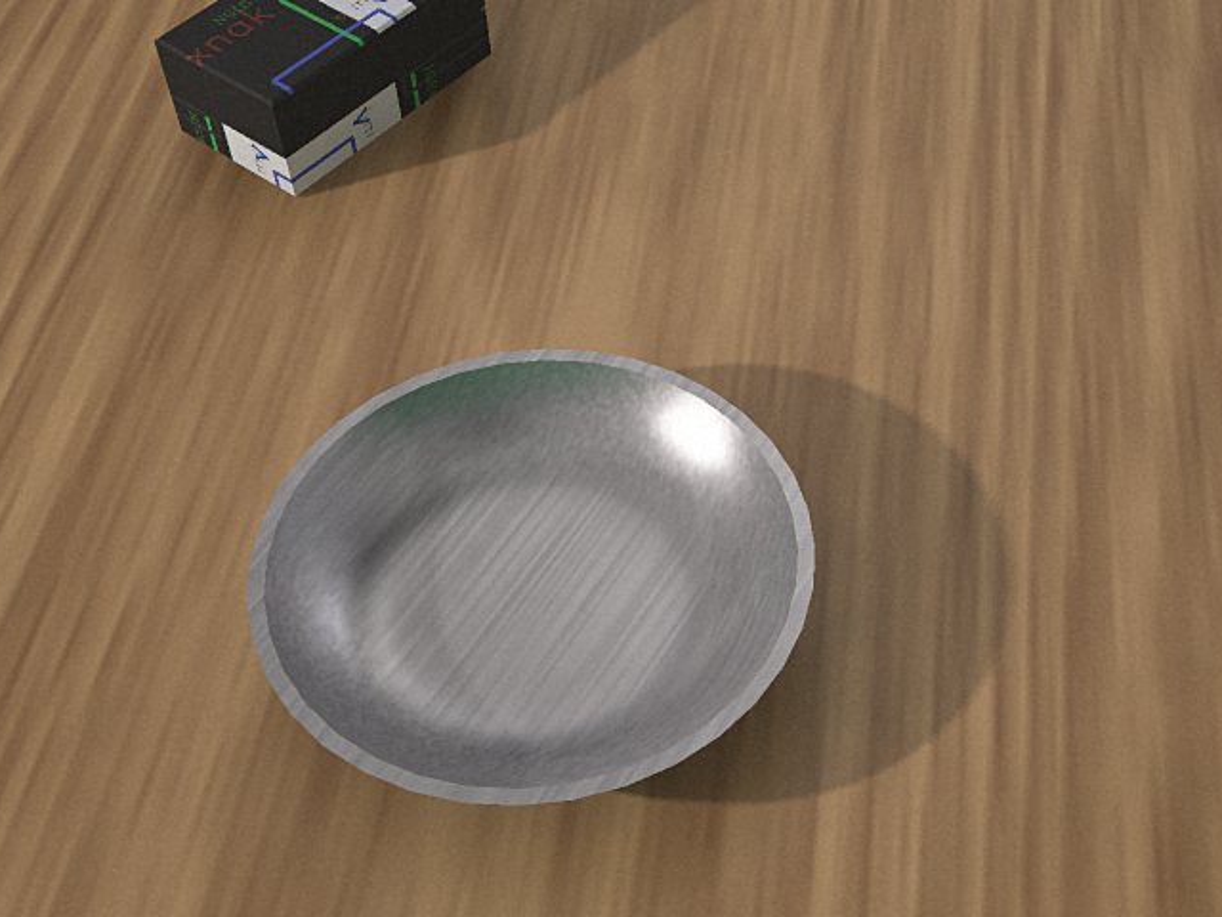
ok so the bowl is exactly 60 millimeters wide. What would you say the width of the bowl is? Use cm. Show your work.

Real size = 6.0 cm (given)
There's nothing to calculate: the width is 6.0 cm.
